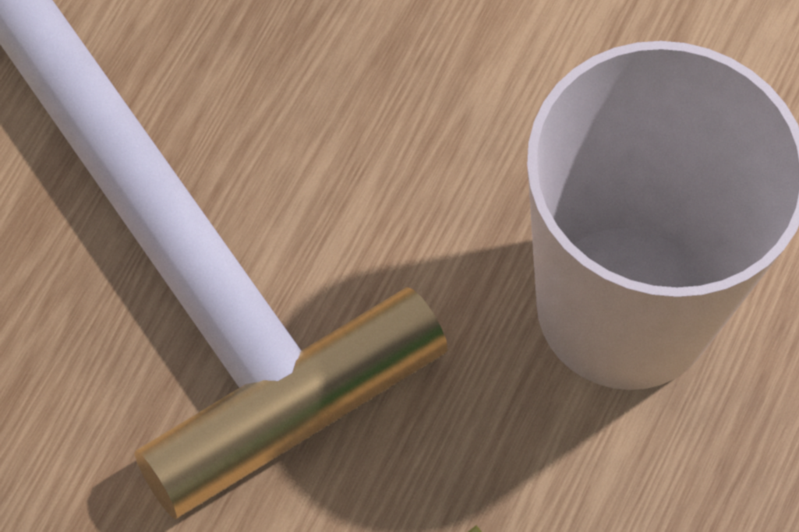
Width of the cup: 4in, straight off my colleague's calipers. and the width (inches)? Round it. For the cup, the width is 4in.
